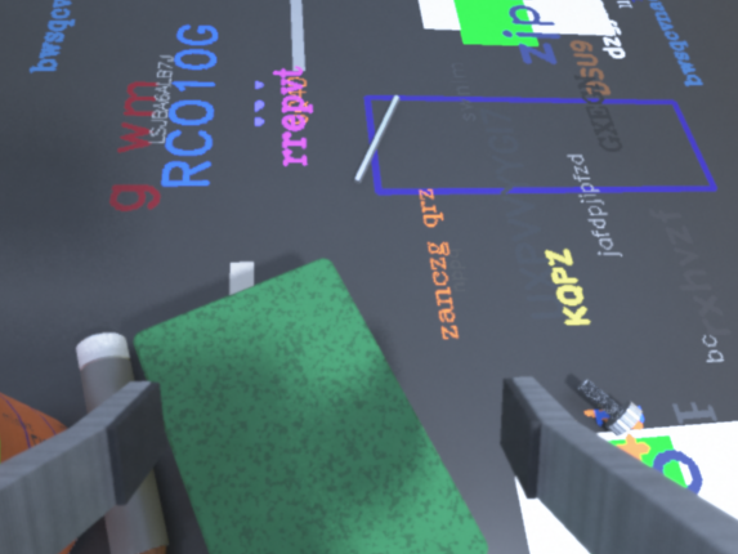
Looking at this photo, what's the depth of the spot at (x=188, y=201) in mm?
Estimated at 239 mm.

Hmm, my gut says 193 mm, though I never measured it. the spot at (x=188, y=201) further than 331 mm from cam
No.

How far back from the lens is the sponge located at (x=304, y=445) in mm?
Close to 164 mm.

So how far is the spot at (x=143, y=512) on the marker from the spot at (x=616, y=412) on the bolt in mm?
~177 mm

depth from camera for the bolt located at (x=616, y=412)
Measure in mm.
Estimated at 205 mm.

